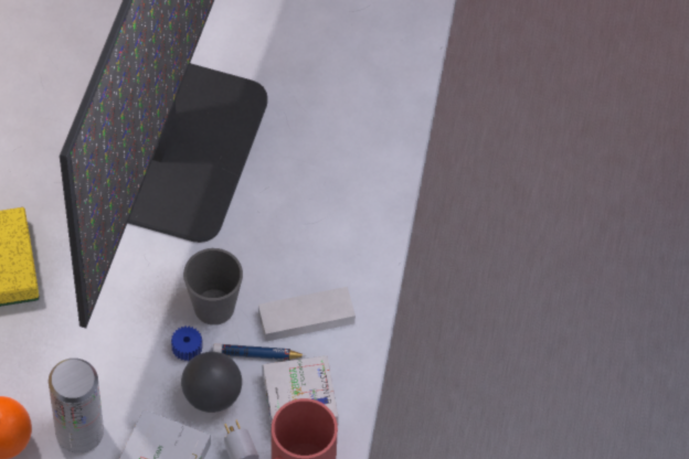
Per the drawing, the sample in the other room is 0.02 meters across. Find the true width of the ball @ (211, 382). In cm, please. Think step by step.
Depth ≈ 336.9 cm
Endpoints: (181, 382), (241, 382)
Apparent size = 241 - 181 = 60 px
Focal length ≈ 3120 px
Physical size = depth * apparent size / focal length = 336.9 * 60 / 3120 = 6.5 cm
